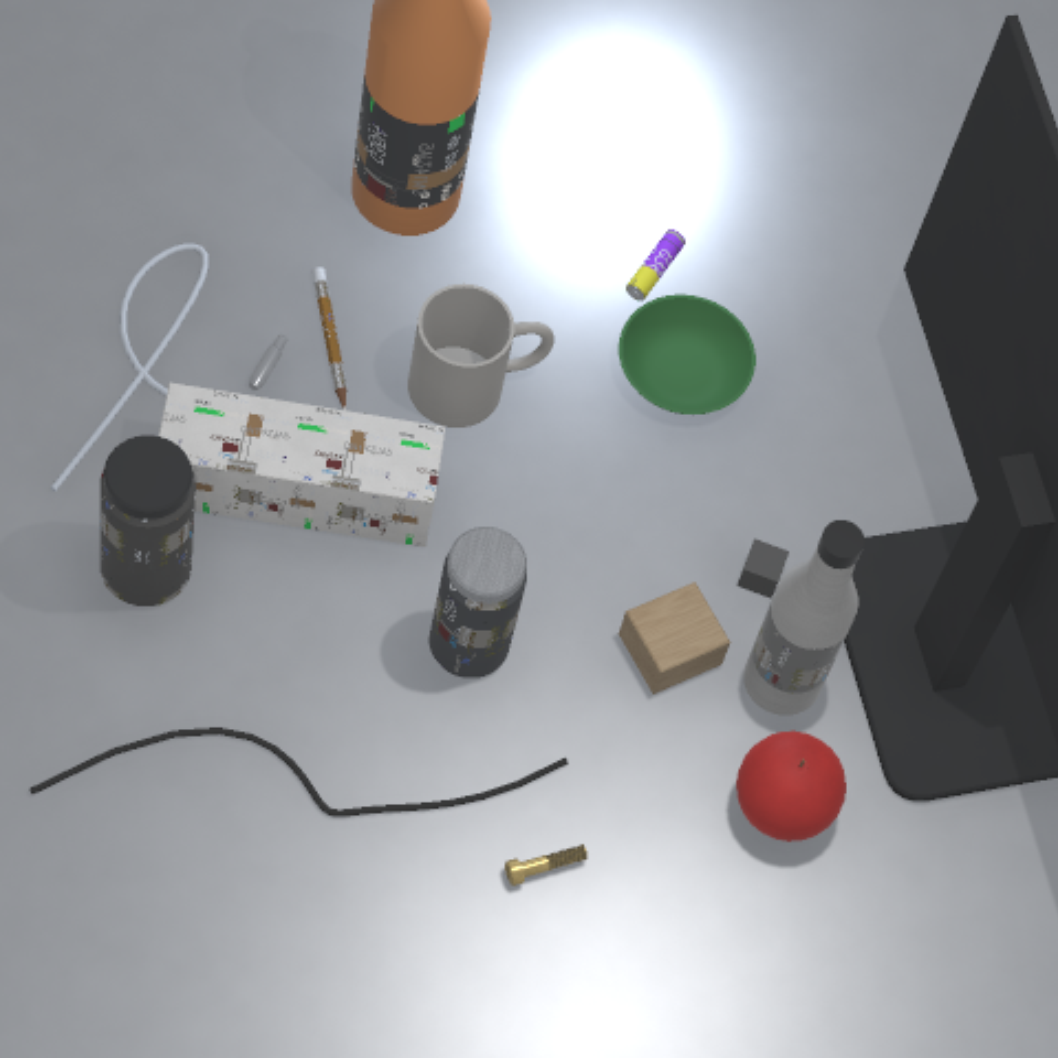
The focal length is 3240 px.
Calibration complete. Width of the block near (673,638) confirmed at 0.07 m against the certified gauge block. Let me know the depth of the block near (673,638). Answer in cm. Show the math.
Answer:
True span ≈ 7.0 cm, as given
Endpoints: (631, 656), (714, 620)
Span in the image = sqrt((714 - 631)^2 + (656 - 620)^2) = 90 px
Distance = focal length * true span / span in the image = 3240 * 7.0 / 90 = 252.0 cm
